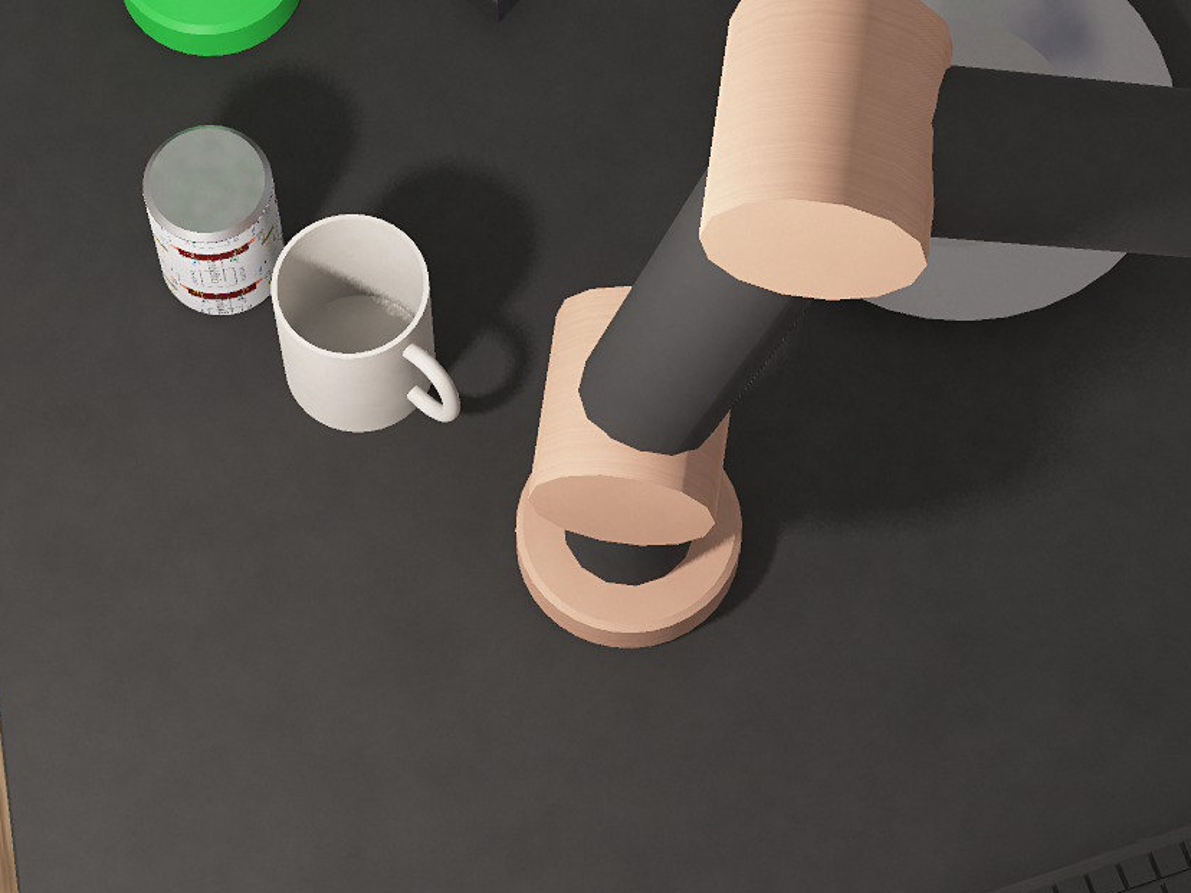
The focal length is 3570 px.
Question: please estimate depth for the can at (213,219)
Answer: The range from the camera to the can at (213,219) is 2.02 m.

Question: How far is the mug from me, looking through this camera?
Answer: In camera coordinates, the mug has a depth of 2.12 m.

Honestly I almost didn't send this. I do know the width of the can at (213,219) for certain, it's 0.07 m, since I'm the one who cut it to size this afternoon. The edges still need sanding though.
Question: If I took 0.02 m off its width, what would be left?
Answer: That comes to 0.05 m.

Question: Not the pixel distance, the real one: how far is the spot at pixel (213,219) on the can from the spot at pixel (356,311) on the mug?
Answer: Between the spot at pixel (213,219) on the can and the spot at pixel (356,311) on the mug, the distance is 0.13 m.

